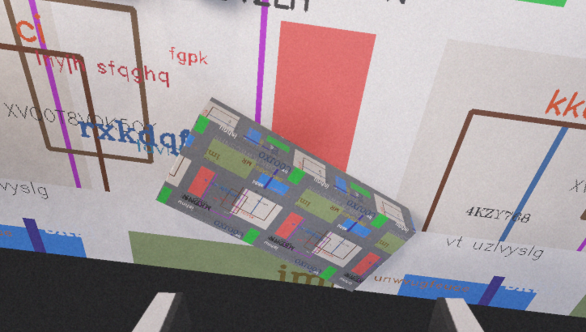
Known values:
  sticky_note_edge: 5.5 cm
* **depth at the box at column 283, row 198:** 19.6 cm
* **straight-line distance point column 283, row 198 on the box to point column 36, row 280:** 141.7 cm
